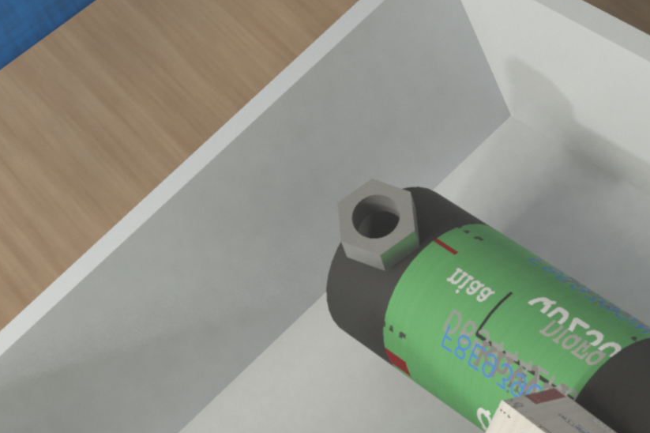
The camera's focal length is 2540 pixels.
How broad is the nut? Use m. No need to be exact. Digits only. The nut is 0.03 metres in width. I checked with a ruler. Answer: 0.03
